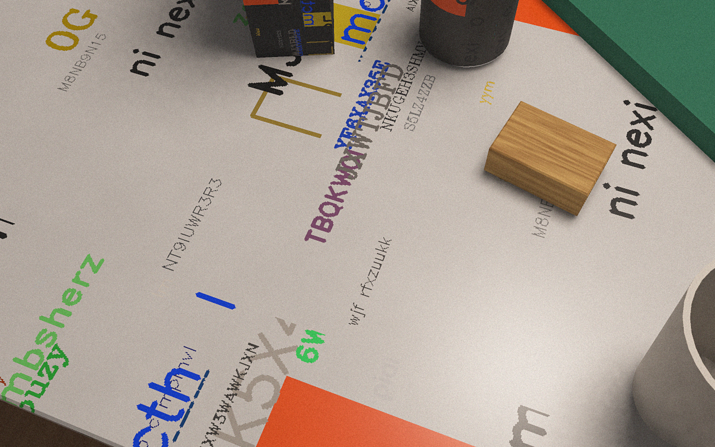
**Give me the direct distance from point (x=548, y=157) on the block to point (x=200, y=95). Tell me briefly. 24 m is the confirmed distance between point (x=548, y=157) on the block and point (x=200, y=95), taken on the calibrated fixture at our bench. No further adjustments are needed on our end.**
I think there's been a mix-up: it looks like 24.3 cm, not 24 m.

